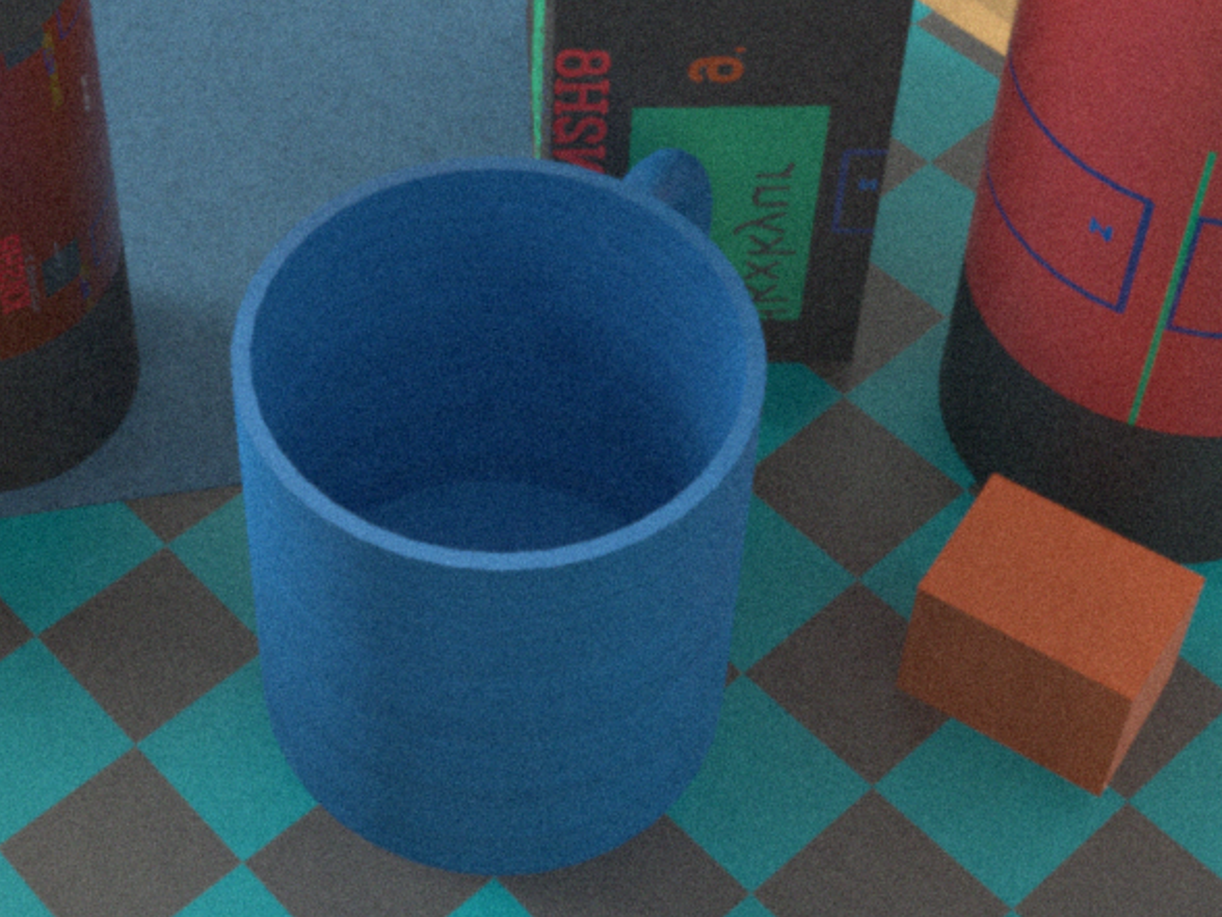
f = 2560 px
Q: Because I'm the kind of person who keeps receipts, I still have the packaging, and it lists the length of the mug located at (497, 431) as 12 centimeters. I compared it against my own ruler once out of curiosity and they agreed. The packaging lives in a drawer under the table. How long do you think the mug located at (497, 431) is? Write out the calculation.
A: Real size ≈ 12.0 cm (your figure)
So the length is 12.0 cm.
